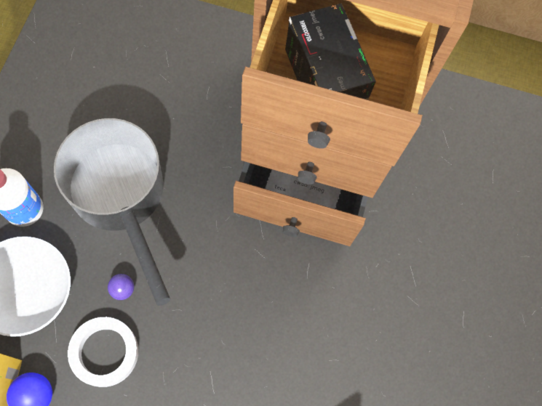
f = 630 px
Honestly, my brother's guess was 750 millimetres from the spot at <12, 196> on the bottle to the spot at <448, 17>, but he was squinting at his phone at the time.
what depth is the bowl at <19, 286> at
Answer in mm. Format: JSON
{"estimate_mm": 1038}
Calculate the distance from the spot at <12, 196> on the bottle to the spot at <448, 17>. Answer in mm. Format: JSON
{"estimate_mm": 682}
